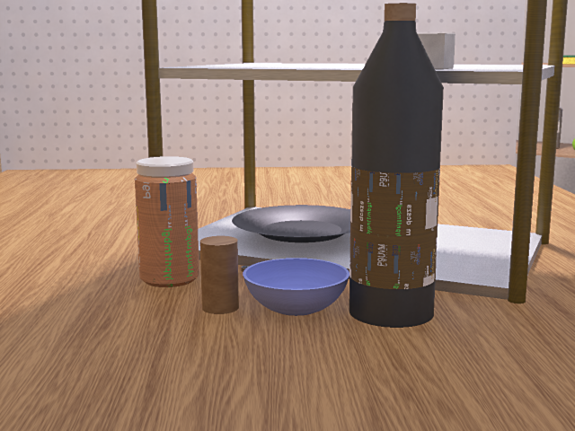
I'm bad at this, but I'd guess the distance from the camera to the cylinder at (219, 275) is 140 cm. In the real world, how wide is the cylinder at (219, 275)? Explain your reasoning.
Distance from the camera: about 76.8 cm
Endpoints: (201, 275), (237, 274)
Size in the image = sqrt((237 - 201)^2 + (275 - 274)^2) = 36 px
Focal length: about 740 px
Actual size = distance from the camera * size in the image / focal length = 76.8 * 36 / 740 = 3.7 cm
